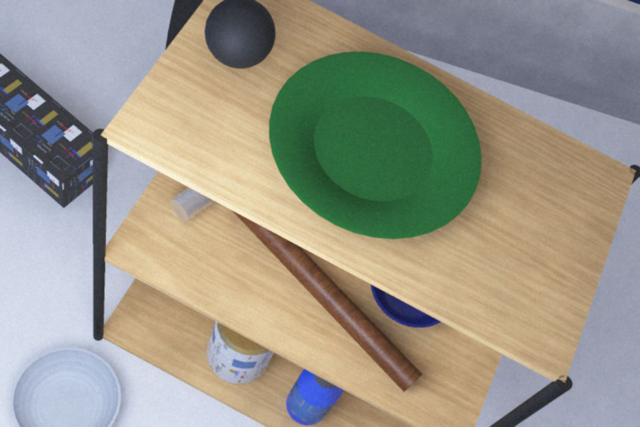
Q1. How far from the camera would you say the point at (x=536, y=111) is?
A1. Approximately 137.5cm.

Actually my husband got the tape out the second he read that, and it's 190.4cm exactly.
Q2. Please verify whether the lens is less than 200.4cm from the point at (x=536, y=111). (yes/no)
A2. Yes.

